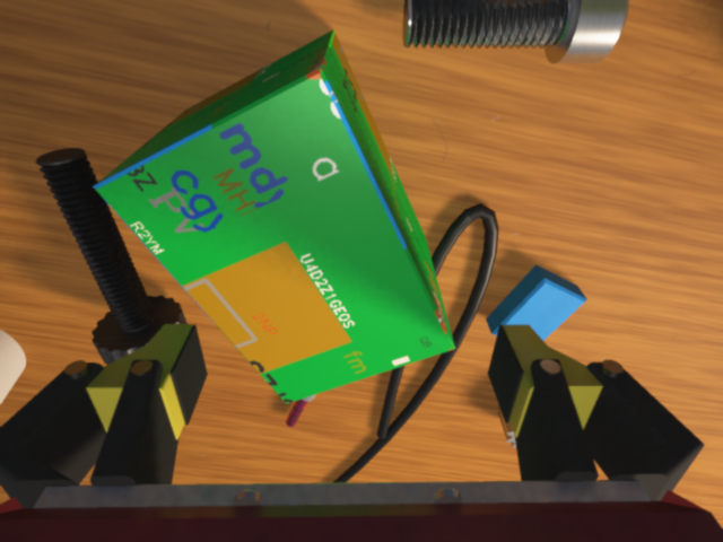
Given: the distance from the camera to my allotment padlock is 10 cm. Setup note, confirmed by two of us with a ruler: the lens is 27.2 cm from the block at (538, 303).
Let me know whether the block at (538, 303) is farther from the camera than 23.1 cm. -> Yes.
